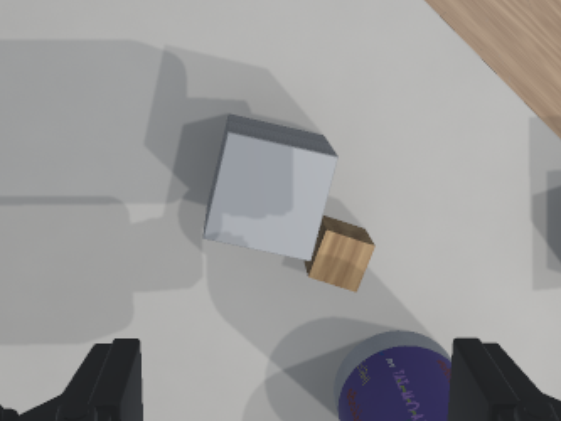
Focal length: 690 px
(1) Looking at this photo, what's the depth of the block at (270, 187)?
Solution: 267 mm or so.
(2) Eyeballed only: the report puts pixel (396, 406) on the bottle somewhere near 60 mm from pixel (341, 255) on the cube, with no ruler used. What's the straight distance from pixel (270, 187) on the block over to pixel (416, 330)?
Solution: That's roughly 120 mm.
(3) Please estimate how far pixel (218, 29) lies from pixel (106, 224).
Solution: I get 102 mm.
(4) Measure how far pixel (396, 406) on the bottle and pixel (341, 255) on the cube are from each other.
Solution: About 64 mm apart.
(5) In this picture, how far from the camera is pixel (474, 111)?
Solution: It's roughly 309 mm from the lens.
